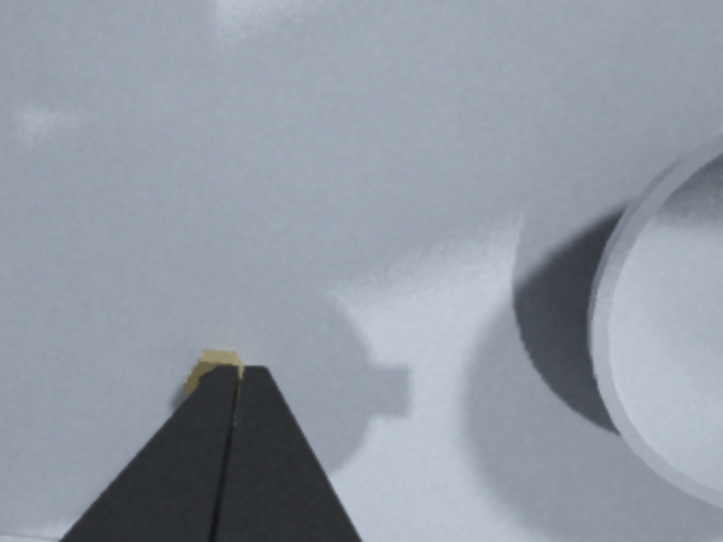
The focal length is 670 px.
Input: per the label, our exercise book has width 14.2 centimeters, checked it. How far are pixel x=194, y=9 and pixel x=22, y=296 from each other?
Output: 7.7 centimeters
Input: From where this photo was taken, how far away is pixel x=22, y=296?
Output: 15.2 centimeters
